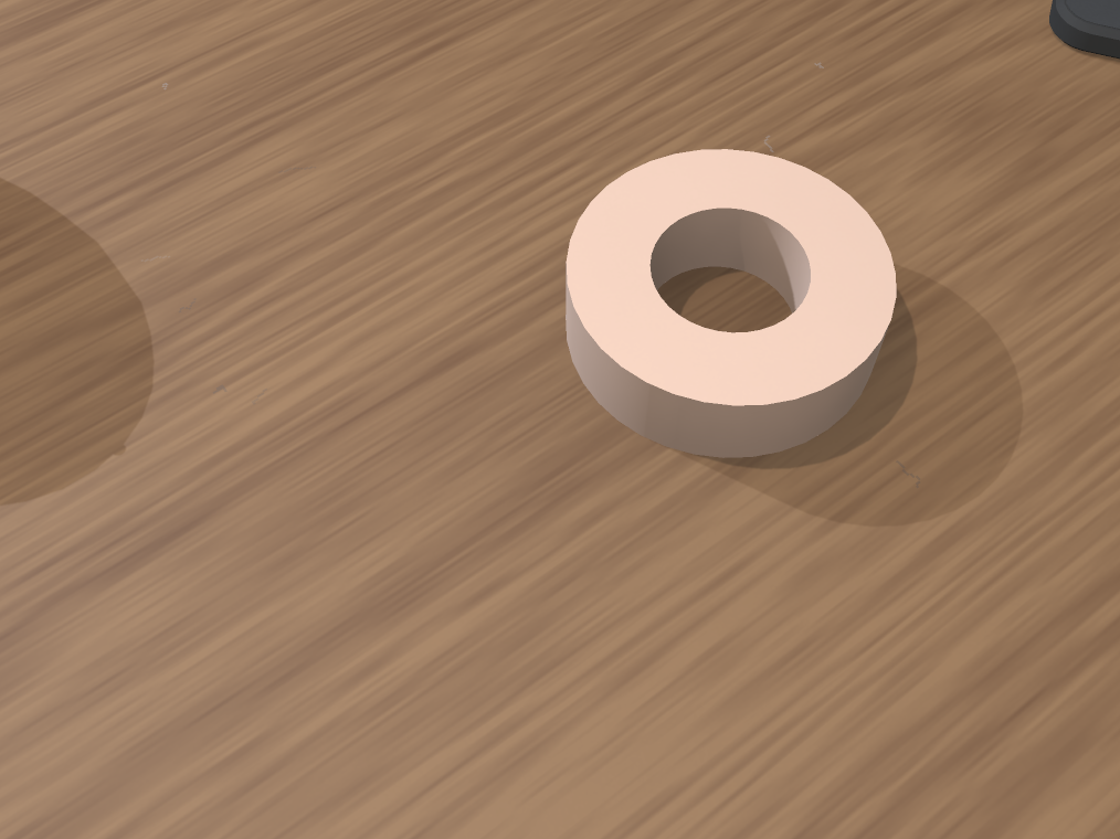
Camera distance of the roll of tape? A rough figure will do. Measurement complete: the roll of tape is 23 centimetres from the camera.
23 centimetres, as you mentioned.
